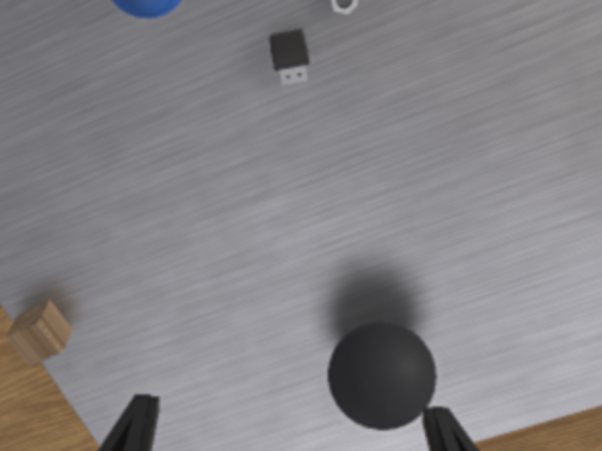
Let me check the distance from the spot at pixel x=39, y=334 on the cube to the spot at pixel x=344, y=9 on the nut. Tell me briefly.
It comes to 266 mm.
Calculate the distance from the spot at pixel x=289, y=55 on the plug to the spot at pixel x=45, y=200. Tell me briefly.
My estimate is 171 mm.
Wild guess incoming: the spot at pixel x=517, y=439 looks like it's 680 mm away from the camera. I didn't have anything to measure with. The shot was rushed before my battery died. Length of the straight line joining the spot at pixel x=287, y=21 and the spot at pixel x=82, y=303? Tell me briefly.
They're about 222 mm apart.
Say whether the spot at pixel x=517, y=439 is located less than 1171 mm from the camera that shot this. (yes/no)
No
